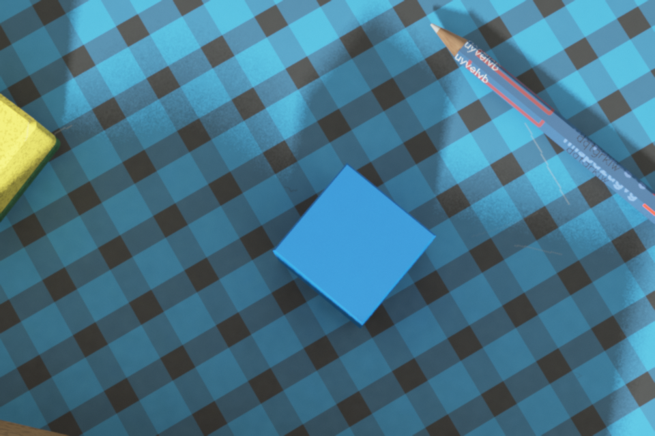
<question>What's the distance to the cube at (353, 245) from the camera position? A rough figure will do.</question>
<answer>0.4 m</answer>
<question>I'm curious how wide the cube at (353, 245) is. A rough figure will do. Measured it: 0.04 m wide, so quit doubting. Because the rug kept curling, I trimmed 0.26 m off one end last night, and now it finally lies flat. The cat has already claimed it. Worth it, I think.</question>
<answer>0.04 m</answer>
